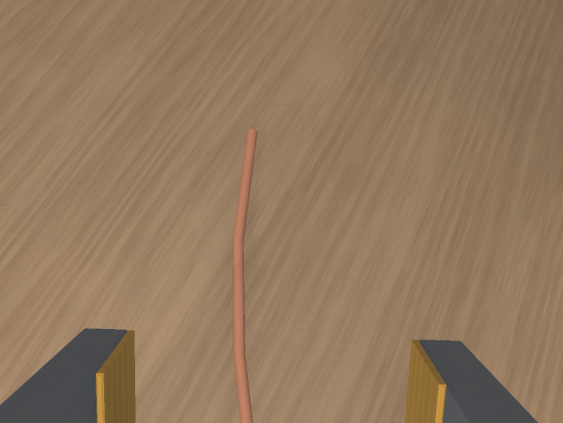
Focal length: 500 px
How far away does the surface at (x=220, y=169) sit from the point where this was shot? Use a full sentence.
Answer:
The surface at (x=220, y=169) has a depth from the camera of 0.181 m.
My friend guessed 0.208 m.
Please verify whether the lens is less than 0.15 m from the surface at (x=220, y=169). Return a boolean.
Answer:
false
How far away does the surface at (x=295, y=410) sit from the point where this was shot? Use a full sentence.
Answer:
Seen from the camera, the surface at (x=295, y=410) lies at a depth of 0.153 m.
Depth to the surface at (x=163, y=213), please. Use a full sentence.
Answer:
The range from the camera to the surface at (x=163, y=213) is 0.172 m.
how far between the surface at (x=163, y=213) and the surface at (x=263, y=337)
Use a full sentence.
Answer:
Between the surface at (x=163, y=213) and the surface at (x=263, y=337), the distance is 0.054 m.
